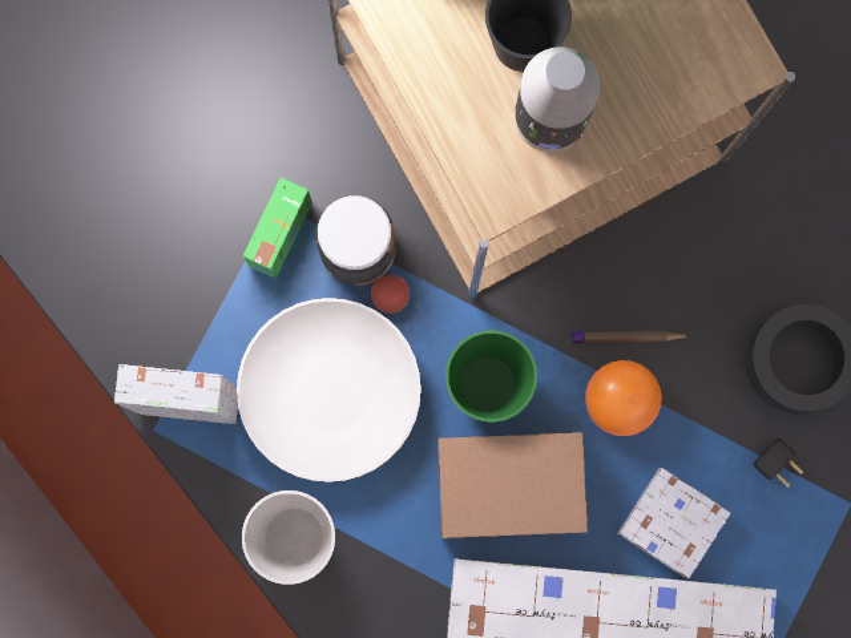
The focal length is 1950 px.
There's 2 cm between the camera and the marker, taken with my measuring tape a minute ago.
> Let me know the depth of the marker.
Roughly 2 meters. The 2 cm figure must have the wrong number or unit.
